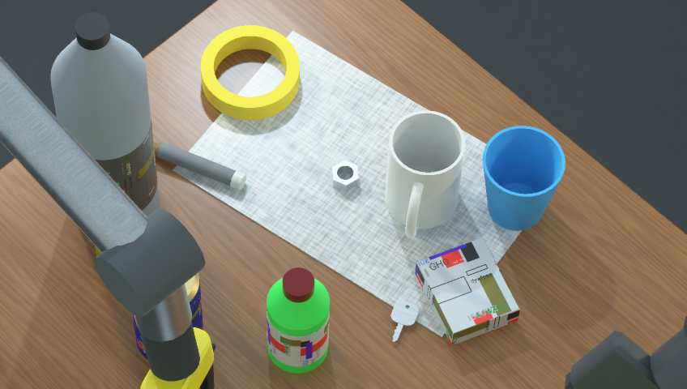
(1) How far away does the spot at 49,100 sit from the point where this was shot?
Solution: approximately 10.3 feet
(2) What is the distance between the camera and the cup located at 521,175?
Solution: approximately 7.2 feet
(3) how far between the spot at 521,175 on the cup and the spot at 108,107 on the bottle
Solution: approximately 1.5 feet
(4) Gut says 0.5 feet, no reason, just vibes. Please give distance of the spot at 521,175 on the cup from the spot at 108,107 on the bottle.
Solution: approximately 1.5 feet
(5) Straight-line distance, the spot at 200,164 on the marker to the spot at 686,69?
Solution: approximately 3.9 feet
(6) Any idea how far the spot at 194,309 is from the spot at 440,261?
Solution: approximately 0.9 feet
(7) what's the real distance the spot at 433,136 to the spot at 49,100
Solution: approximately 3.6 feet
